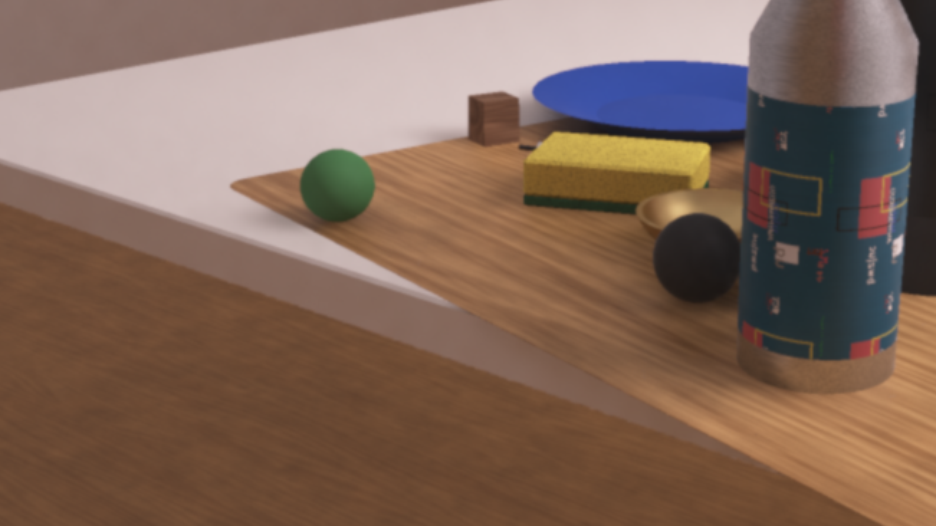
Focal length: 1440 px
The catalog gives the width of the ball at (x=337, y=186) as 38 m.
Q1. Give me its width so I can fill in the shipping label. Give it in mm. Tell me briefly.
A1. I think there's been a mix-up: it looks like 38 mm, not 38 m.

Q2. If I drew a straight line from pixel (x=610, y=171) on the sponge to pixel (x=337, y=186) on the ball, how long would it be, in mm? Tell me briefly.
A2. It's about 149 mm.

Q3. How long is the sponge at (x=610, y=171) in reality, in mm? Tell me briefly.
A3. That's around 106 mm.

